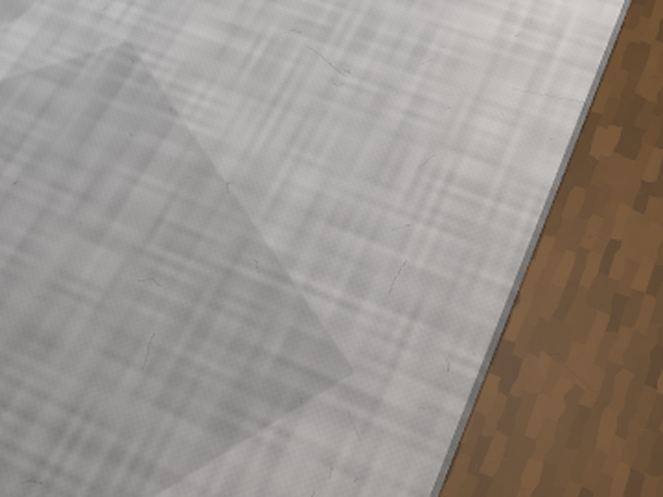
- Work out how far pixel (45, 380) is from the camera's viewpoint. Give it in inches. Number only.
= 8.8
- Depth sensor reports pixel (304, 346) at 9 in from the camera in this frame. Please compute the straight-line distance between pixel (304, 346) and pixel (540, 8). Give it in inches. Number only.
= 5.5
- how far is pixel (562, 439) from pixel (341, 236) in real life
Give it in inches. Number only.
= 26.5
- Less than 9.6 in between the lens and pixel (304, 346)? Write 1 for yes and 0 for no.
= 1
